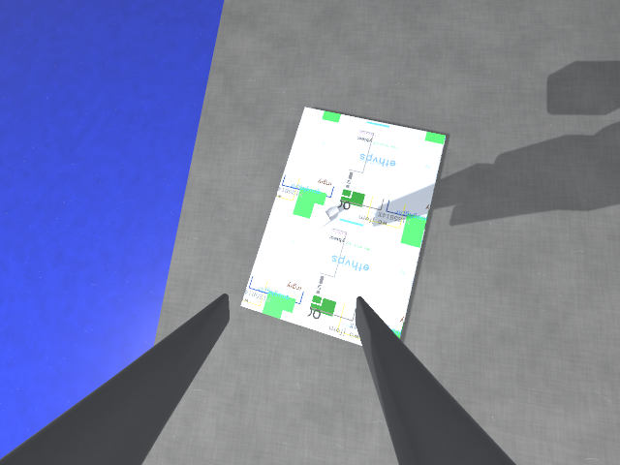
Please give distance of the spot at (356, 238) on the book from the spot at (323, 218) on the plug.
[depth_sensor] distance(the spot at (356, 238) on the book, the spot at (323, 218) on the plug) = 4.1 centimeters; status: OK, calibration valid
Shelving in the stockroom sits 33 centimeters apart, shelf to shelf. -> 4.1 centimeters
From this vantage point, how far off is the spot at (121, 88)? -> 125.6 centimeters
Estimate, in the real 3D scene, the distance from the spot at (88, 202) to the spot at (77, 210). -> 6.5 centimeters
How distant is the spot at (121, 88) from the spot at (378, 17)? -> 149.3 centimeters
